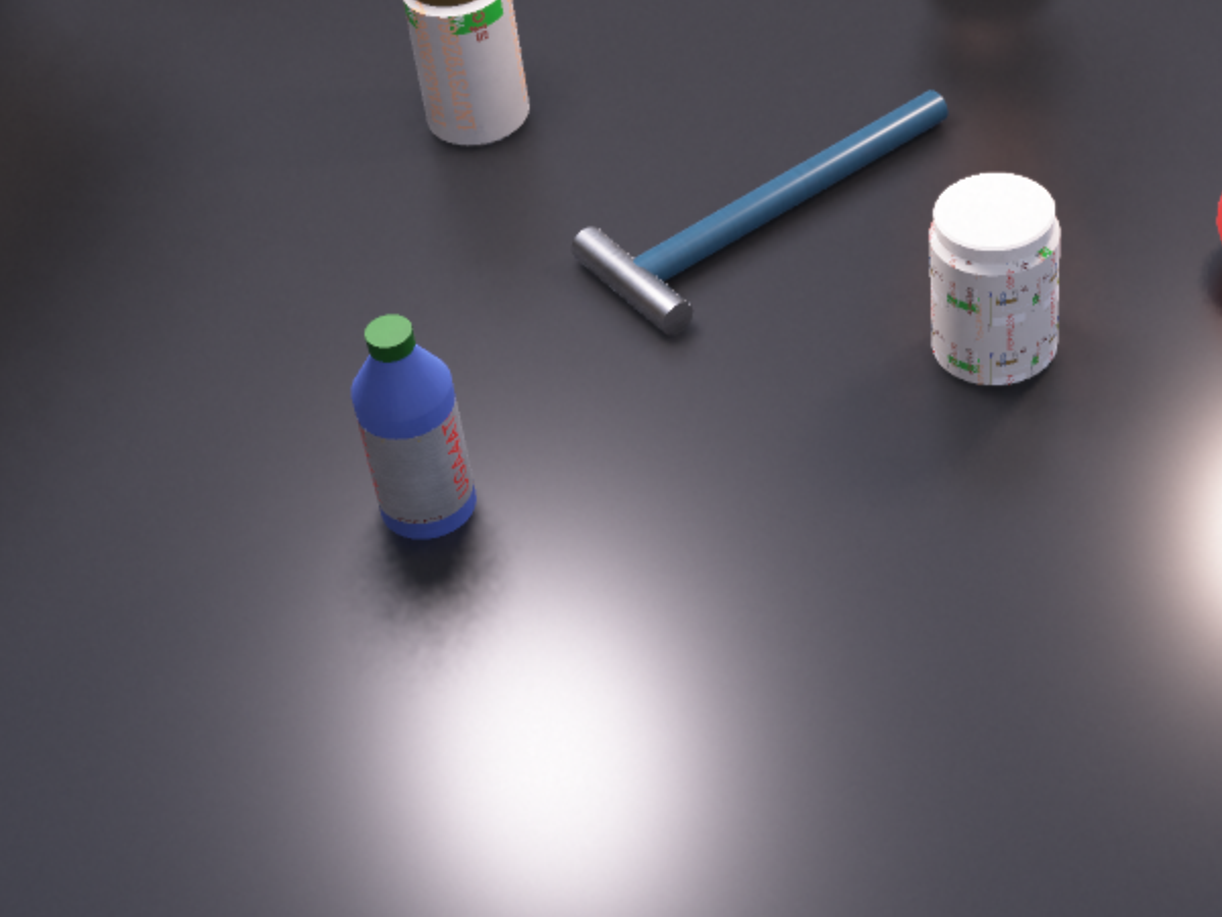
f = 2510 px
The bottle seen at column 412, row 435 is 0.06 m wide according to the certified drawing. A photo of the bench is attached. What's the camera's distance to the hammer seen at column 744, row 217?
The camera is 1.73 m from the hammer seen at column 744, row 217.
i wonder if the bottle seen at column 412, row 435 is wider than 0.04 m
Yep.
